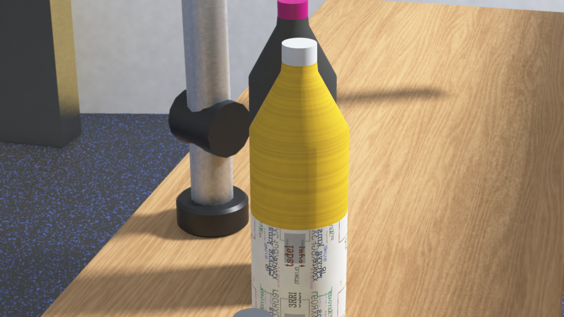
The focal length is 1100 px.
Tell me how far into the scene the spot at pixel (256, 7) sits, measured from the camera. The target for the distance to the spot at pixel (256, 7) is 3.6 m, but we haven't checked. 4.084 m.
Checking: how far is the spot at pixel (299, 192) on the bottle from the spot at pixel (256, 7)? 3.201 m.
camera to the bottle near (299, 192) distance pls 0.94 m.
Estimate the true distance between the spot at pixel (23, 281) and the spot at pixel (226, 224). 1.923 m.
